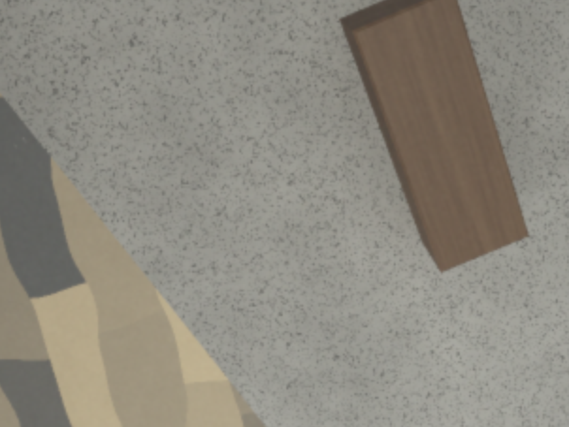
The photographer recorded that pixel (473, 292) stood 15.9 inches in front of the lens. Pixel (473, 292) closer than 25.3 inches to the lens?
Yes
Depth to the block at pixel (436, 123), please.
13.2 inches
